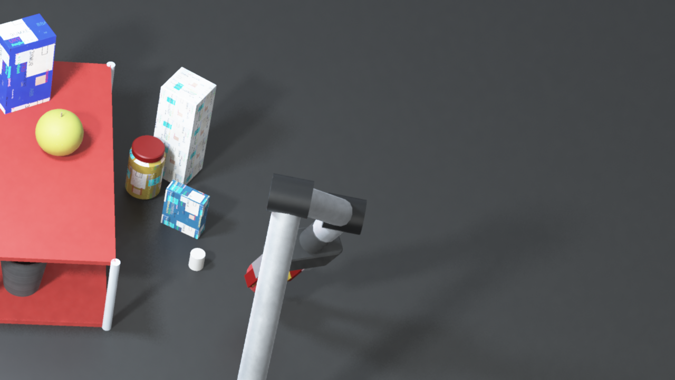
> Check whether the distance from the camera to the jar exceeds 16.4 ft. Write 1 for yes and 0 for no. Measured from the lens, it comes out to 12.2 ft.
0
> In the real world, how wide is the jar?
0.2 ft
